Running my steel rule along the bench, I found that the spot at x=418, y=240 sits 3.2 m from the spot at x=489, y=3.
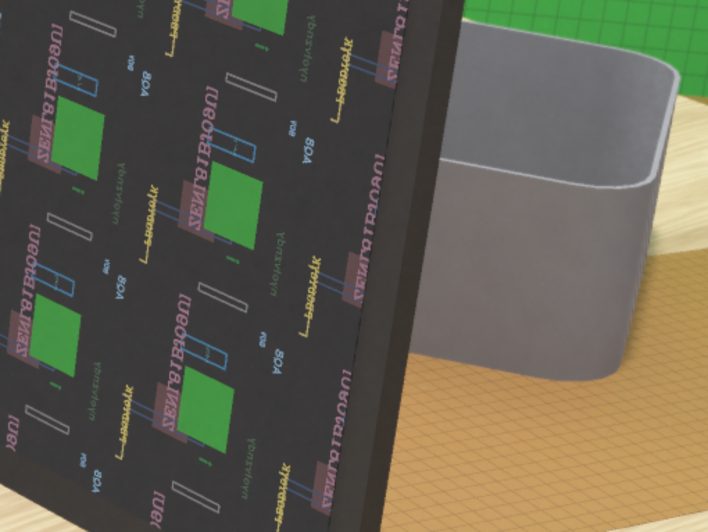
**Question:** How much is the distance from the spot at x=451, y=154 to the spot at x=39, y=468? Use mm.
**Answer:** 758

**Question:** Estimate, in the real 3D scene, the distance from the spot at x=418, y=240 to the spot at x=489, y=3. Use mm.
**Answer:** 3200

